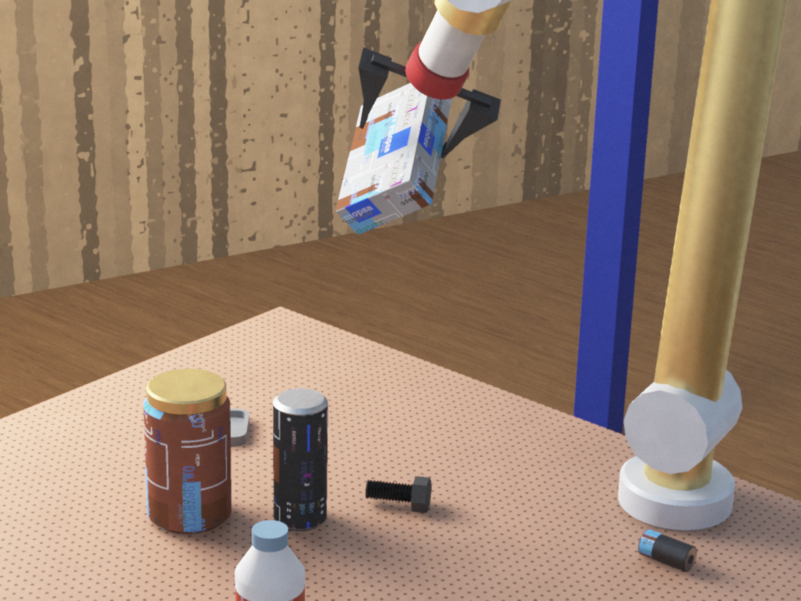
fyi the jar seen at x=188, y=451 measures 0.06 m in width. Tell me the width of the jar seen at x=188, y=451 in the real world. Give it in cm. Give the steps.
Actual size ~ 6.0 cm (as stated)
Answer: 6.0 cm
